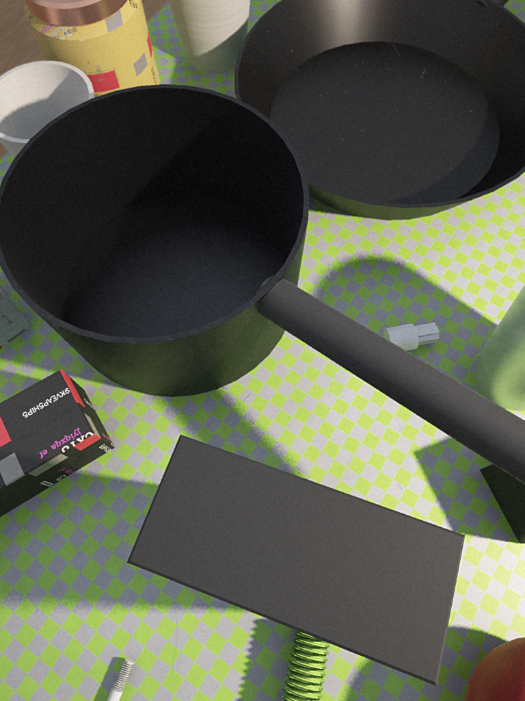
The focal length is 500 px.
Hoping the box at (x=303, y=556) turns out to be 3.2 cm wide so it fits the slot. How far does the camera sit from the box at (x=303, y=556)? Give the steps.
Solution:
True size ≈ 3.7 cm
Edge pixels: (281, 623), (335, 489)
Size in the image = √((335 − 281)² + (623 − 489)²) = 144 px
Depth = focal length × true size ÷ size in the image = 500 × 3.7 ÷ 144 = 12.8 cm
